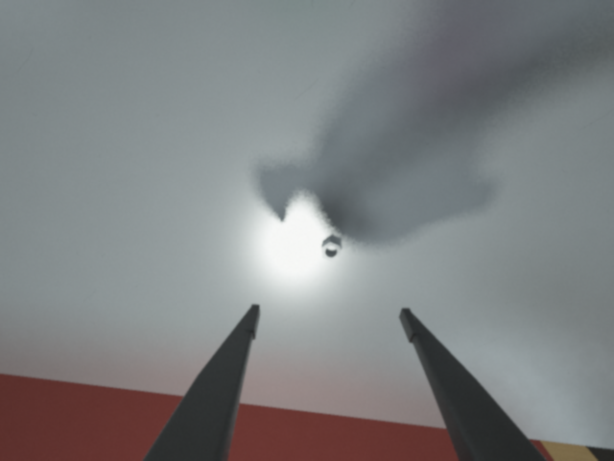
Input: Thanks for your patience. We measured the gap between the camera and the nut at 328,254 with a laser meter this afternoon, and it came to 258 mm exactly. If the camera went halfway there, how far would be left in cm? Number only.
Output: 12.9
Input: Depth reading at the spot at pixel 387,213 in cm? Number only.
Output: 24.3
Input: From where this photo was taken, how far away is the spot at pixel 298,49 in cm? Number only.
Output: 19.8
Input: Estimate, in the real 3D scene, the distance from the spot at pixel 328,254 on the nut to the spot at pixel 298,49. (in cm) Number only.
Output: 18.9
